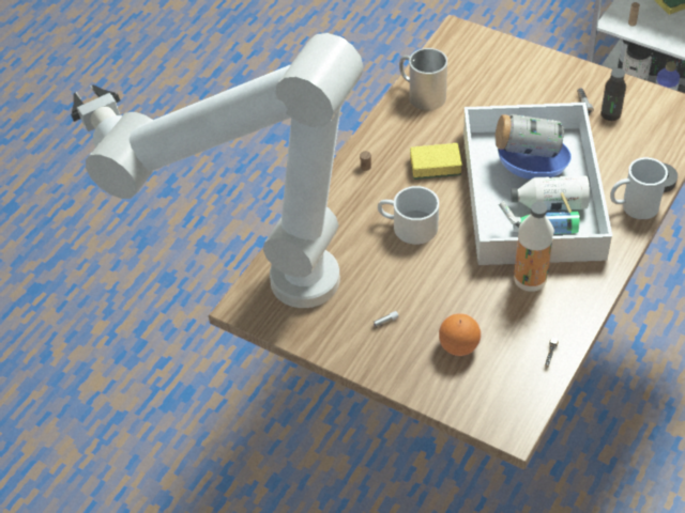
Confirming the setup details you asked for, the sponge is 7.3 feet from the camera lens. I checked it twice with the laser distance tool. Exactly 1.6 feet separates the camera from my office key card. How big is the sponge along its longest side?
0.3 feet

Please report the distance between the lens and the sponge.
7.3 feet

